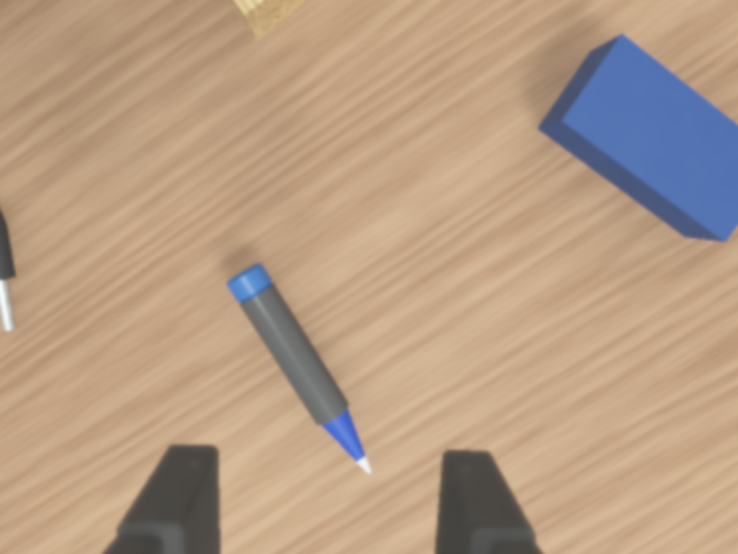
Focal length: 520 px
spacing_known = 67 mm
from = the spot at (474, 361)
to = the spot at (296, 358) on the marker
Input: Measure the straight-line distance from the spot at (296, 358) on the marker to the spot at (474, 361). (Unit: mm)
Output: It comes to 67 mm.
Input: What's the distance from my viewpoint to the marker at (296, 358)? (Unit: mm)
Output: The depth is 174 mm.
